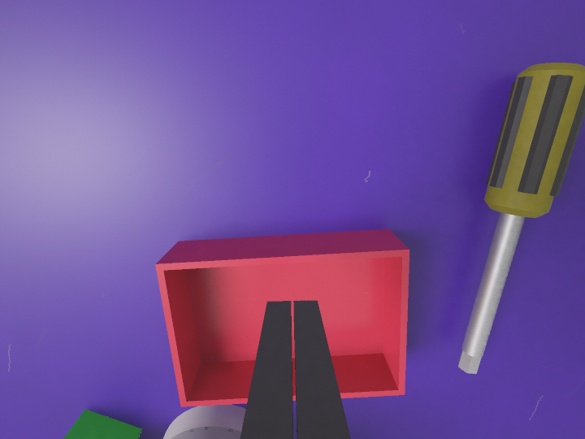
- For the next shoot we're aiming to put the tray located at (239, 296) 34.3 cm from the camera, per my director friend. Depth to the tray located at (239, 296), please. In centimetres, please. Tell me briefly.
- The depth at the tray located at (239, 296) is 16.5 cm.
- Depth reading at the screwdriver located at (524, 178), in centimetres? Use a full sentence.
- Seen from the camera, the screwdriver located at (524, 178) lies at a depth of 13 cm.
